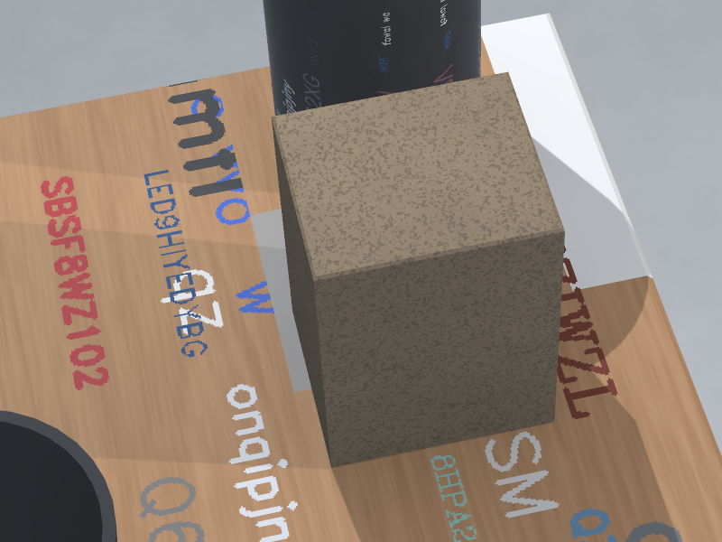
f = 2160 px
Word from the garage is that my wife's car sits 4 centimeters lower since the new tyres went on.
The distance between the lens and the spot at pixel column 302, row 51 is 64 centimeters.
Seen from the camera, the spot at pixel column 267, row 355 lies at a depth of 65 centimeters.
